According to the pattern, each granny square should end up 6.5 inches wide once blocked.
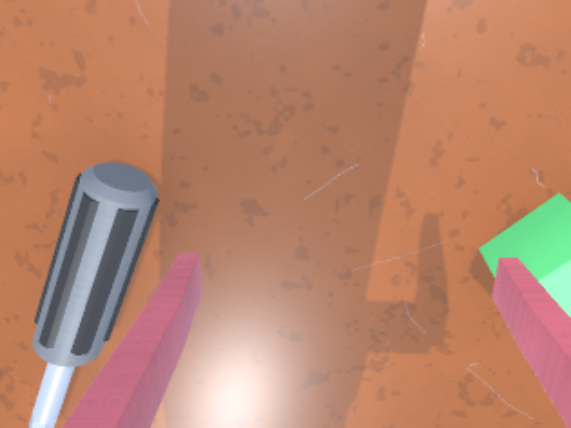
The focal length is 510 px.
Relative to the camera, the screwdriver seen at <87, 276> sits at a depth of 7 inches.
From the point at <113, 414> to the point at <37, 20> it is 5.5 inches.
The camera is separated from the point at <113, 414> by 3.2 inches.
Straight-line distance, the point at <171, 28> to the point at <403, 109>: 3.2 inches.
